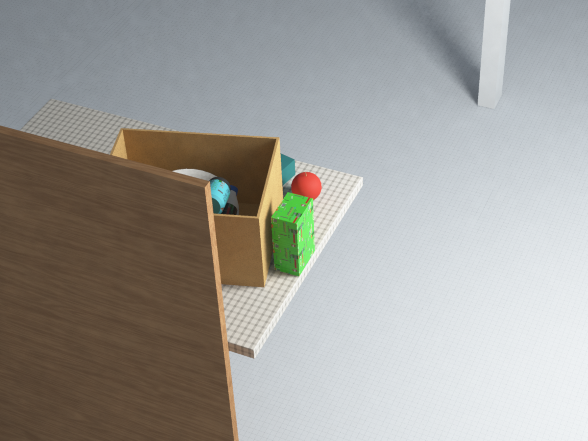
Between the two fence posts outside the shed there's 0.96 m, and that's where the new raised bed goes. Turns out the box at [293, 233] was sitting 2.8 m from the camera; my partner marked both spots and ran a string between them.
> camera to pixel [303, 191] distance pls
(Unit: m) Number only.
3.05
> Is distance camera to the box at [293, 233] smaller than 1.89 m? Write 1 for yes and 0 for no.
0
